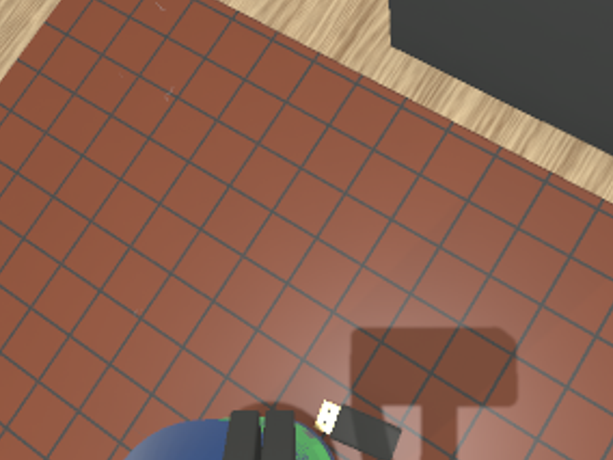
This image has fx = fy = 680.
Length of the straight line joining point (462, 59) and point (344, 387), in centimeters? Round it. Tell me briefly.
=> Roughly 79 cm in a straight line.
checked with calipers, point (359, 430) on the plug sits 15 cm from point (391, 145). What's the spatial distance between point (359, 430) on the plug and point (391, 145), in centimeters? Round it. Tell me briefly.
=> 15 cm
